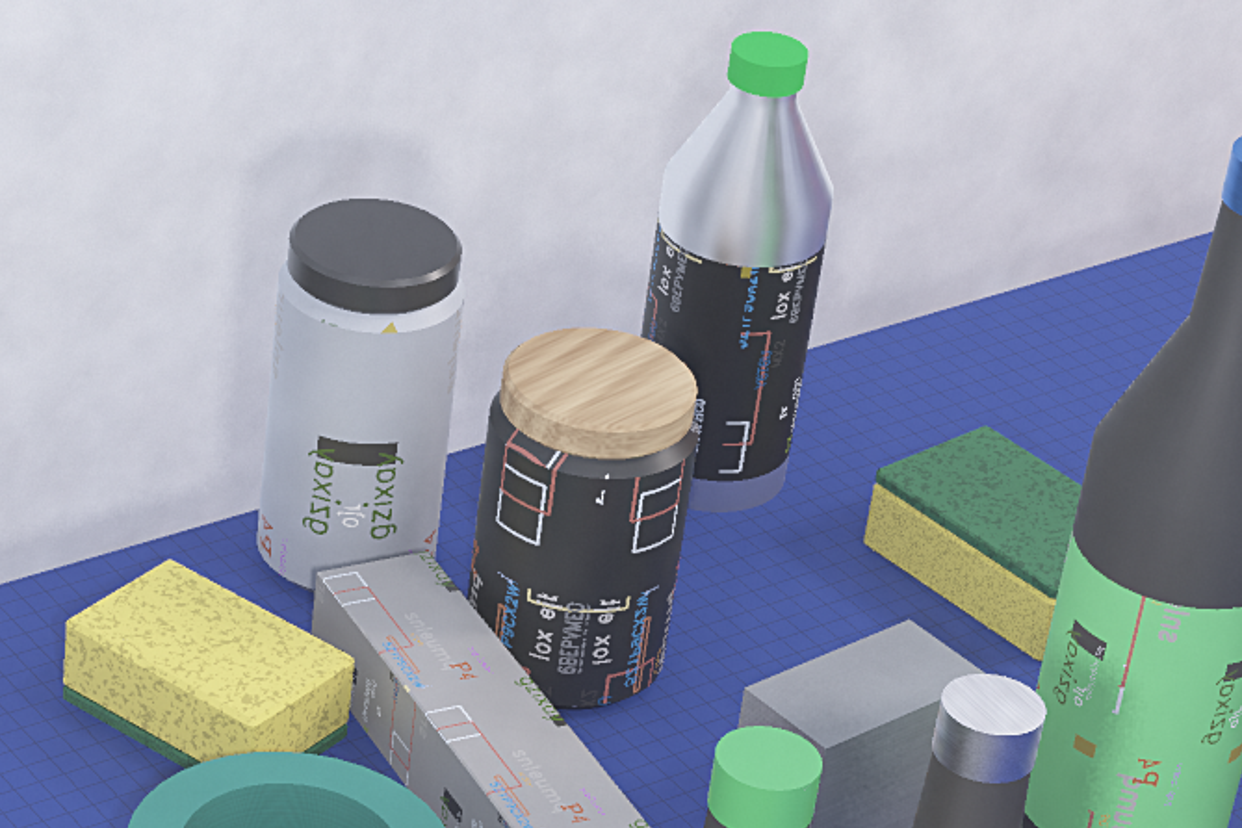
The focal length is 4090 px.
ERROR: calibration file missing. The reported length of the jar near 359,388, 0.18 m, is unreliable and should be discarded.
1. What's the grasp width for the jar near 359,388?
approximately 0.07 m
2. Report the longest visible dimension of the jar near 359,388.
approximately 0.14 m
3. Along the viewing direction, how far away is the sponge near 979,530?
approximately 1.61 m
